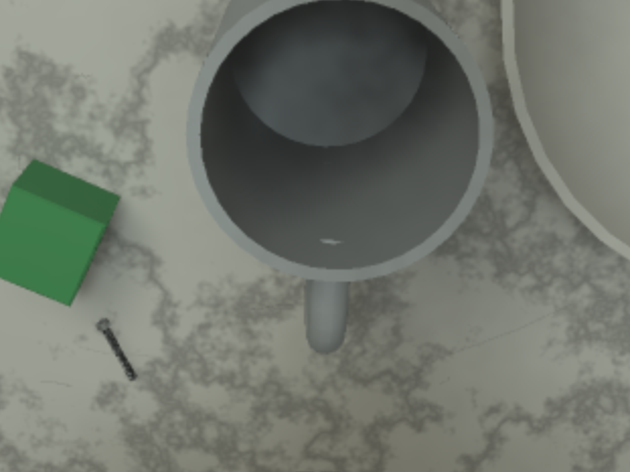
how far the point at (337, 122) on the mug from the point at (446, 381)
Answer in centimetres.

10

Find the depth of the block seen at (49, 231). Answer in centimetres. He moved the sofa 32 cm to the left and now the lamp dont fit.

32

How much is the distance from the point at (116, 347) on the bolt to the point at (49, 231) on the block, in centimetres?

6

